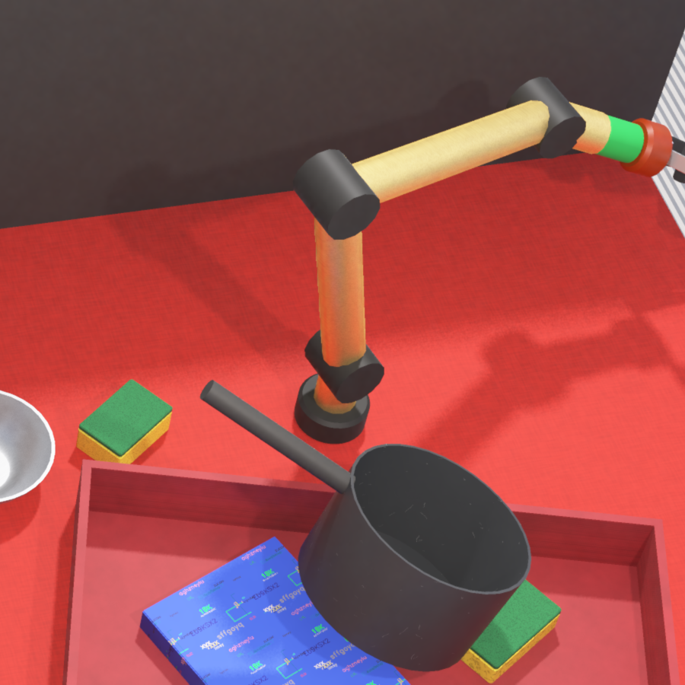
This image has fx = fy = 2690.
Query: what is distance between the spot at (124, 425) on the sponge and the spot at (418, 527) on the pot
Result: about 0.33 meters
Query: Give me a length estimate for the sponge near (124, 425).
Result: about 0.1 meters
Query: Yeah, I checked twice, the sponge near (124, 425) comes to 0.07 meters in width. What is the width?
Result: 0.07 meters
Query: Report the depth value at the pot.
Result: about 2.92 meters
